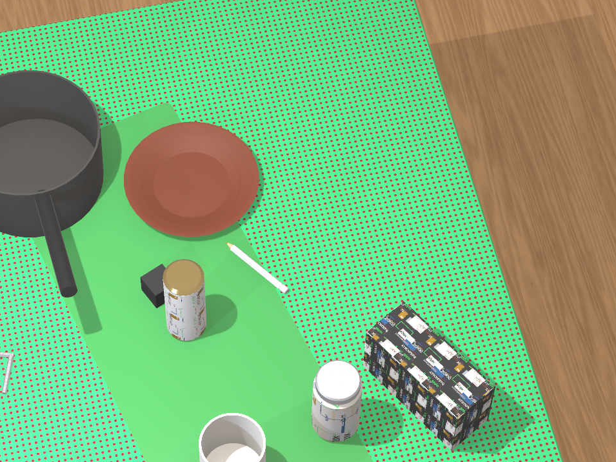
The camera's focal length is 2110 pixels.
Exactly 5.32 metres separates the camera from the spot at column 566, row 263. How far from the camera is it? According to the information above, 5.32 metres.
